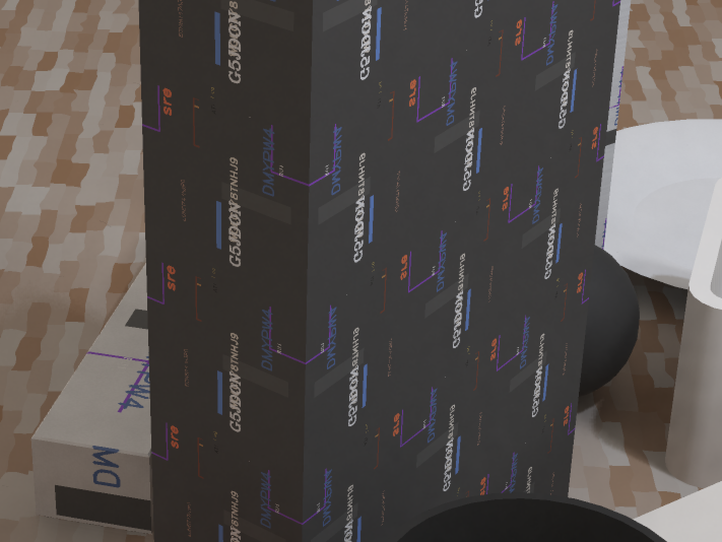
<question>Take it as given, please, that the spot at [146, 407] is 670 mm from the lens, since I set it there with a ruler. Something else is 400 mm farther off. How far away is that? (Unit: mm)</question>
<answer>1070</answer>
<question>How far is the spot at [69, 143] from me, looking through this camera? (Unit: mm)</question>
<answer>924</answer>
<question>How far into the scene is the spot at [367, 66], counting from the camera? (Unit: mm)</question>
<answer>479</answer>
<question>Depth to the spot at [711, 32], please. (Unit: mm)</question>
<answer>1066</answer>
